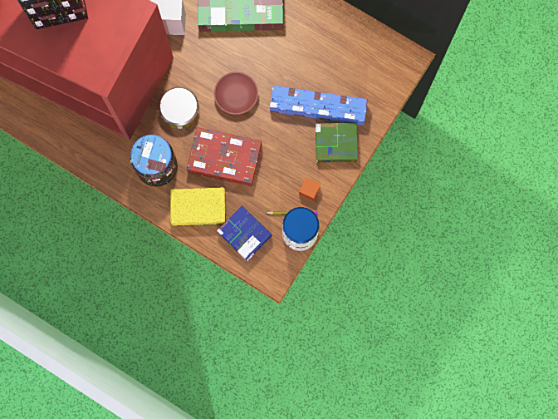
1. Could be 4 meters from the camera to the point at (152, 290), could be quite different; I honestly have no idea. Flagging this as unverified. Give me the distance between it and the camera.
That's 2.99 meters.
